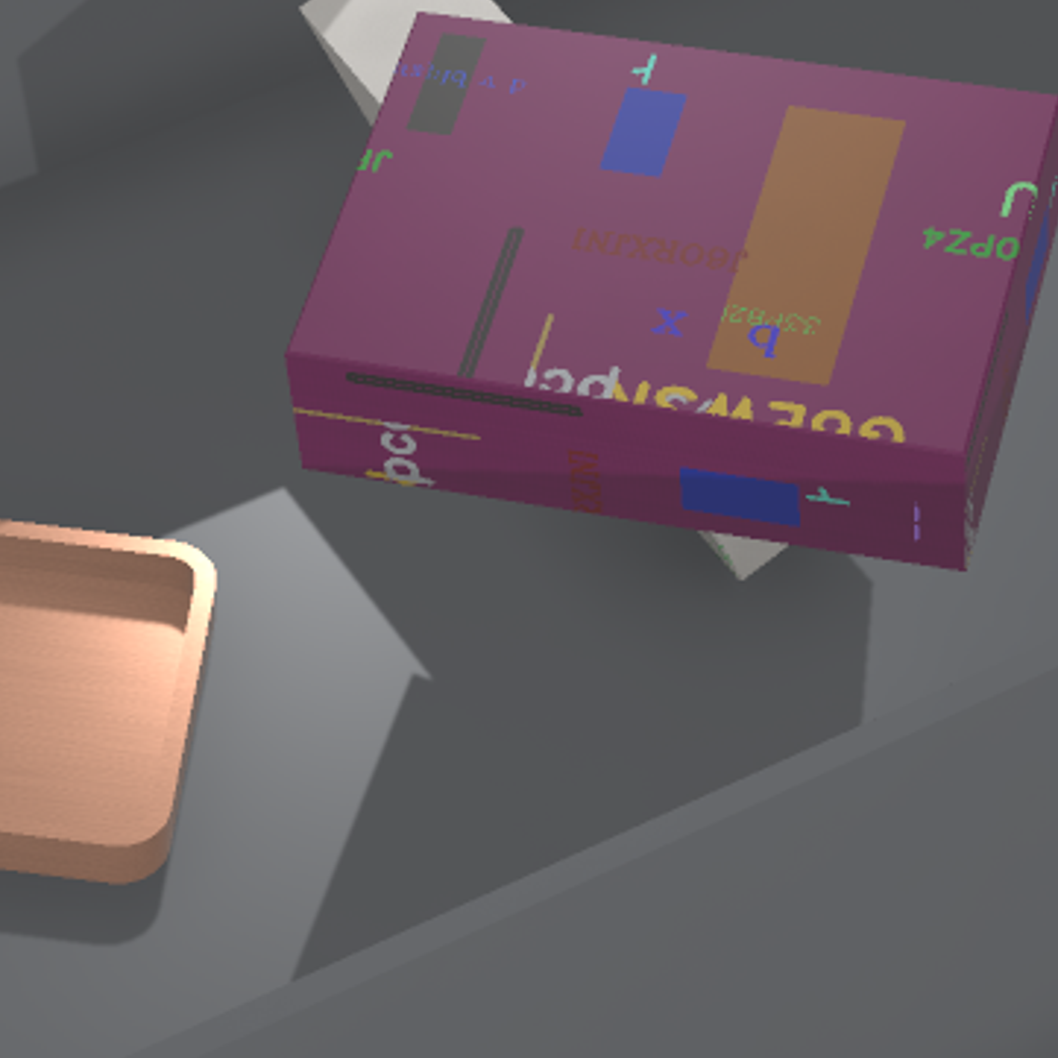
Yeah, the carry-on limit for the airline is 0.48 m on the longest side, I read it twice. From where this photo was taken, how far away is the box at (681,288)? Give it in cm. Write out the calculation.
Real size ≈ 17.0 cm
Endpoints: (334, 228), (1026, 336)
Size in pixels = √((1026 - 334)² + (336 - 228)²) = 700 px
Focal length ≈ 5040 px
Depth = focal length · real size / size in pixels = 5040 · 17.0 / 700 = 122.4 cm
